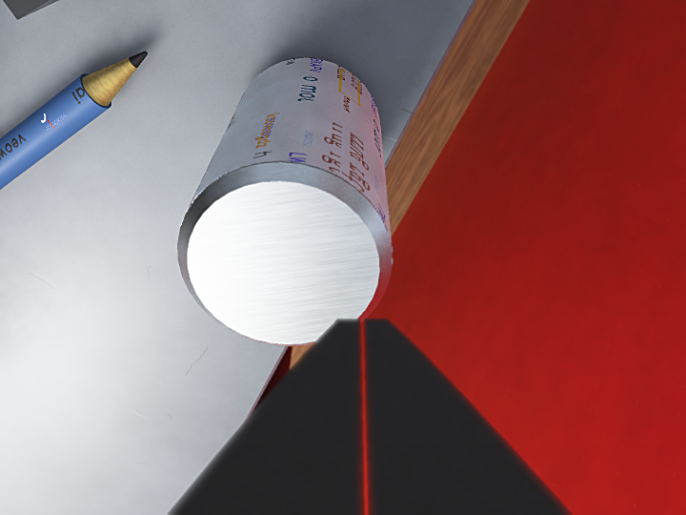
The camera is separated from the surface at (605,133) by 71 cm.
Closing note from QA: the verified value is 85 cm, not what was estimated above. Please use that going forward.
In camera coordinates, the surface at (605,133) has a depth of 85 cm.
